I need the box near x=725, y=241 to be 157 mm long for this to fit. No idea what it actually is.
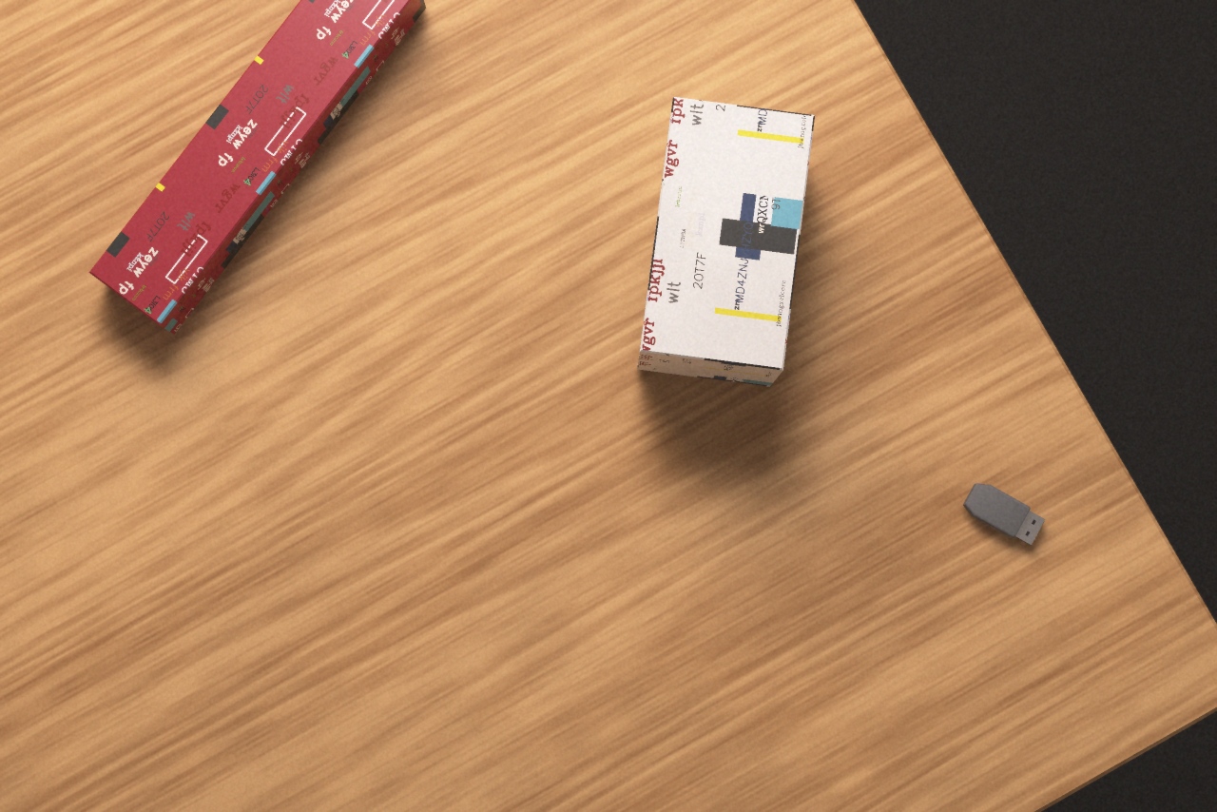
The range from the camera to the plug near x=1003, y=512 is 993 mm.
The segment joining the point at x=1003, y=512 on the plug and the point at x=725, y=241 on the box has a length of 191 mm.
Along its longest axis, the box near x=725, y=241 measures 125 mm.
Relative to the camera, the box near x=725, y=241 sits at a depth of 936 mm.
